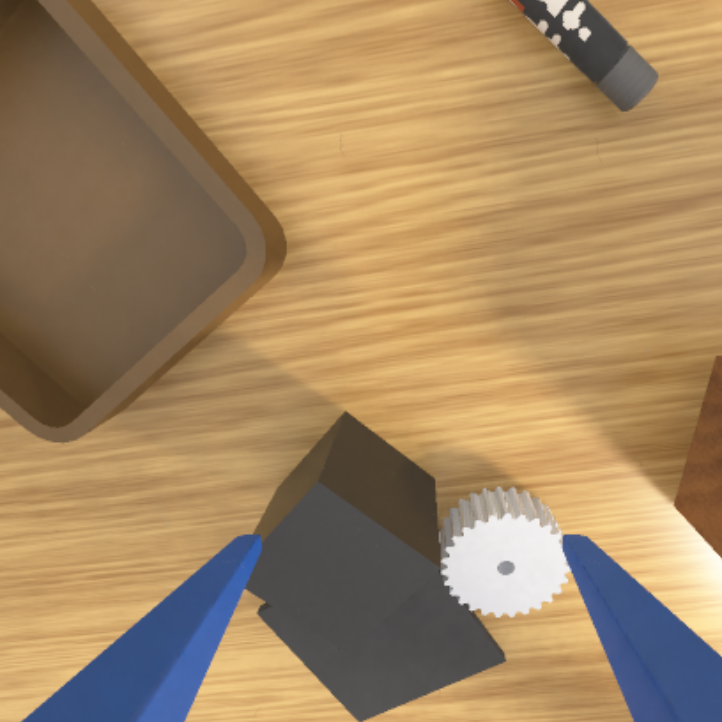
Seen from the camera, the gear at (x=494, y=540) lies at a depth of 5.9 inches.
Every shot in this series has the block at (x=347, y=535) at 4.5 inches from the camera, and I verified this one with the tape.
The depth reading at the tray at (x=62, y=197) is 5.4 inches.
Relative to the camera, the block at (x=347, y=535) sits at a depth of 4.5 inches.
